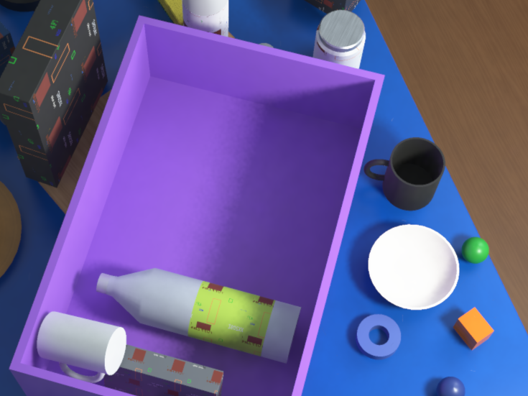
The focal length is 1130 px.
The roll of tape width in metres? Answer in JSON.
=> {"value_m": 0.07}
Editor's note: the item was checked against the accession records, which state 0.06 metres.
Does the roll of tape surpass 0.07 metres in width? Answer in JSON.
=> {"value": false}
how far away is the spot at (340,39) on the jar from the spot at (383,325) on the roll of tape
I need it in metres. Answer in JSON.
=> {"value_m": 0.42}
